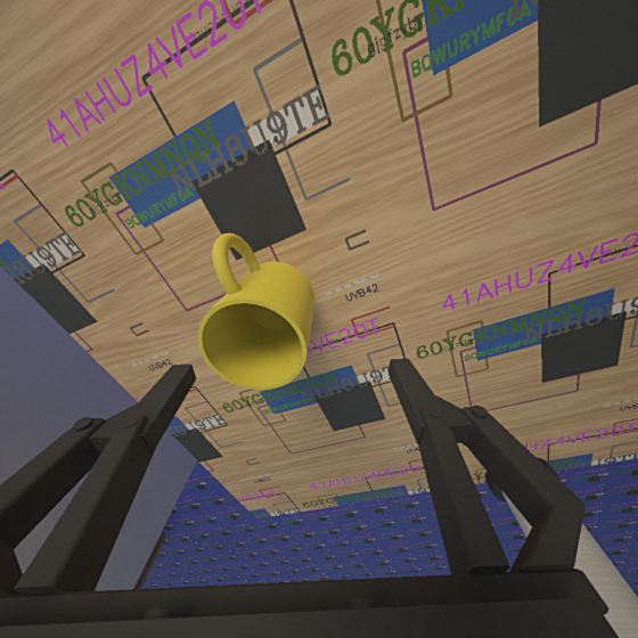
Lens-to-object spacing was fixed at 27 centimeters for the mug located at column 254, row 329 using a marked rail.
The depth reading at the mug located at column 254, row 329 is 27 centimeters.
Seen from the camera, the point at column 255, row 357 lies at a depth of 24 centimeters.
